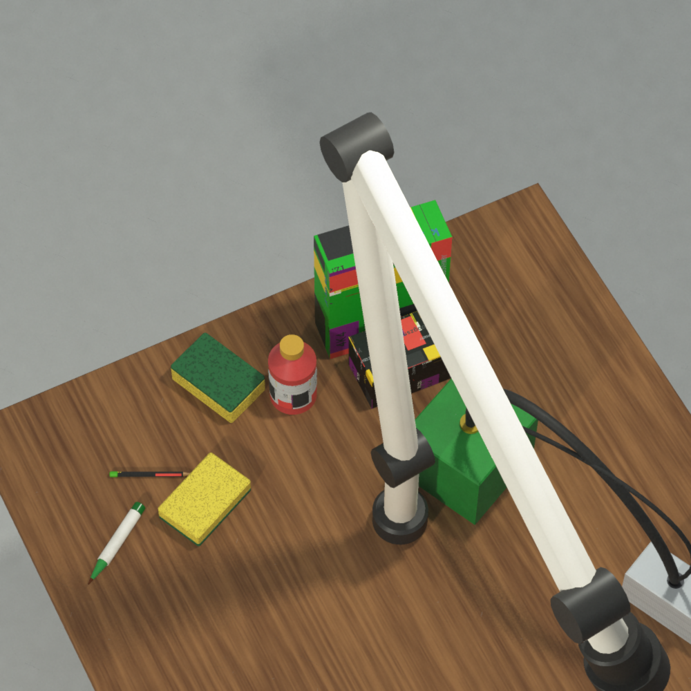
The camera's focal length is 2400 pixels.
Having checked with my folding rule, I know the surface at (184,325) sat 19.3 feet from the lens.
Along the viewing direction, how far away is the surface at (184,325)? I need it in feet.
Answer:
19.3 feet
